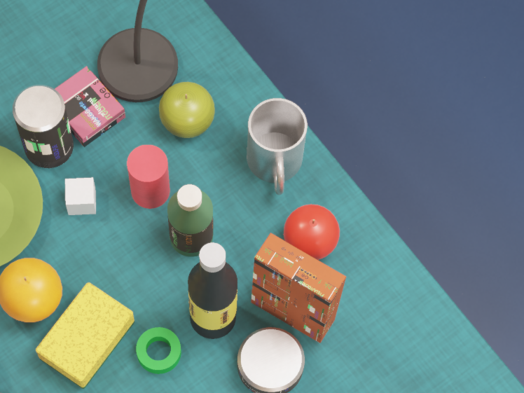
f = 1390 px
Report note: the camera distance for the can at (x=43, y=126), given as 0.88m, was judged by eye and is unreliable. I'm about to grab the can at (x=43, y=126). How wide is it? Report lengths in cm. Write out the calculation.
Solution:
Depth ≈ 176.3 cm
Opposite edges: (19, 134), (67, 119)
Apparent span = √((67 − 19)² + (134 − 119)²) = 50 px
True span = depth × apparent span ÷ focal length = 176.3 × 50 ÷ 1390 = 6.3 cm
